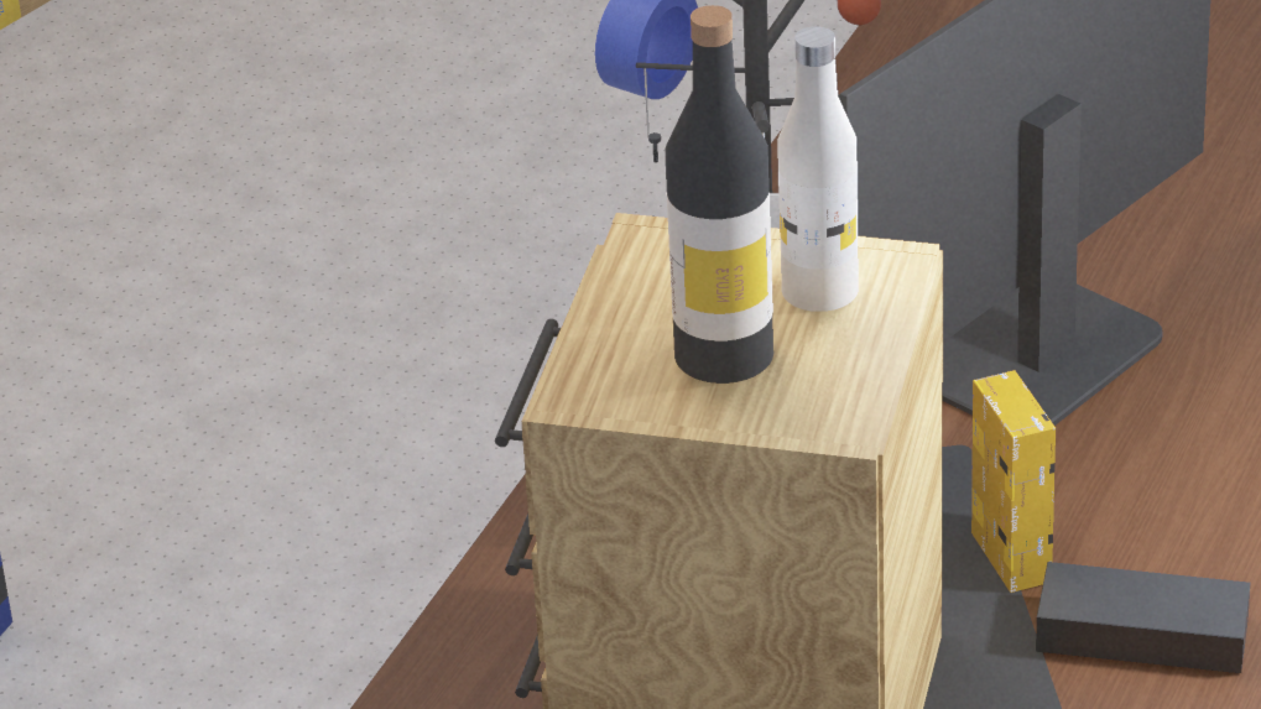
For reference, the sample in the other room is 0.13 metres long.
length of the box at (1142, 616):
0.17 metres
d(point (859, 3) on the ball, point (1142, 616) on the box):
0.74 metres
